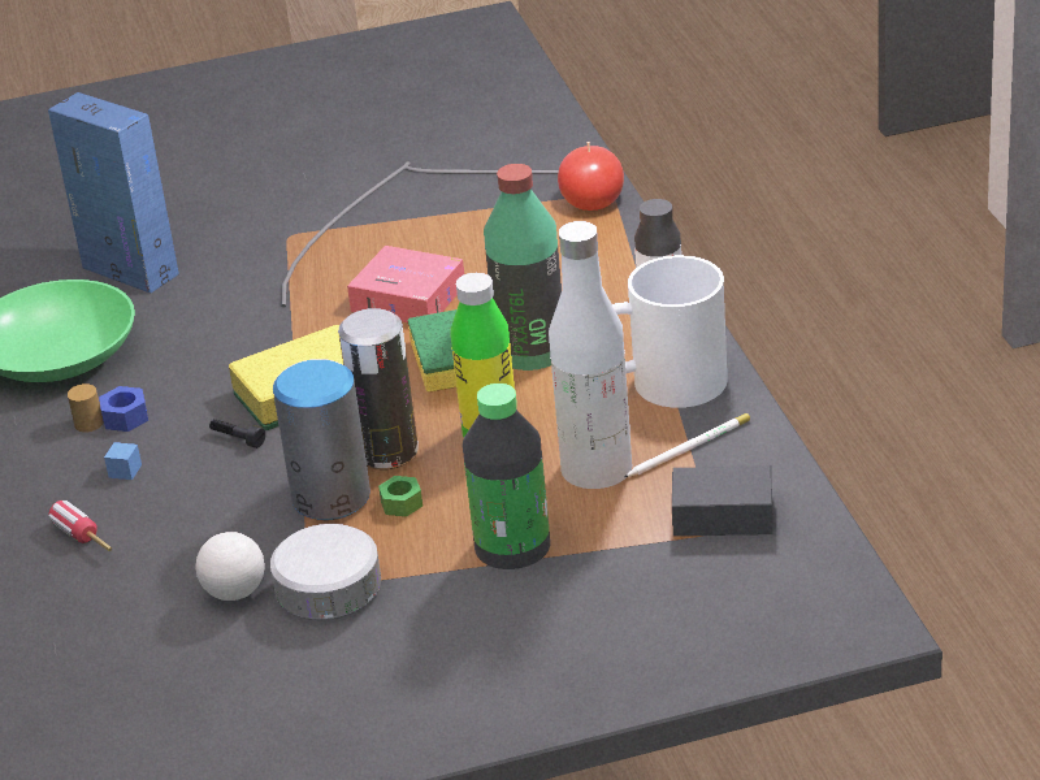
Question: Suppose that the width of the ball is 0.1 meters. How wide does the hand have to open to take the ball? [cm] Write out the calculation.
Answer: Actual size = 10.0 cm (from the question)
No estimate is needed, so the answer is 10.0 cm.
